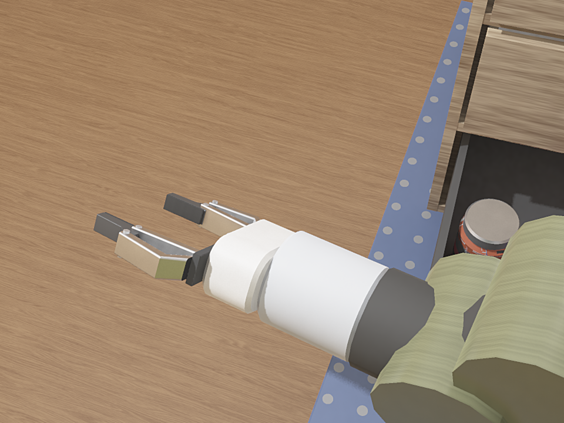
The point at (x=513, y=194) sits 0.973 metres from the camera.
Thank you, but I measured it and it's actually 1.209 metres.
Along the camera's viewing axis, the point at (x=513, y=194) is 1.209 metres out.
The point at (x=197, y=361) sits 2.256 metres from the camera.
